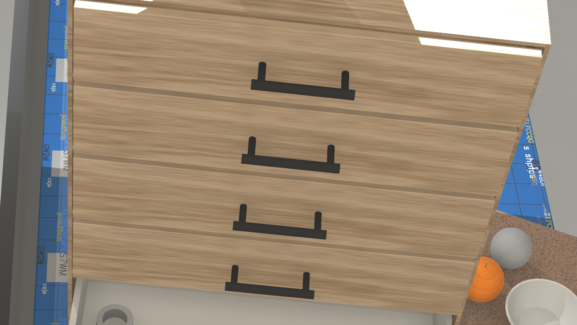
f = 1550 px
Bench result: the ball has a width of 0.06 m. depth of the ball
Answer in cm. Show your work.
Actual size = 6.0 cm (from the question)
Edge pixels: (490, 248), (531, 248)
Size in the image = 531 - 490 = 41 px
Depth = focal length * actual size / size in the image = 1550 * 6.0 / 41 = 226.8 cm
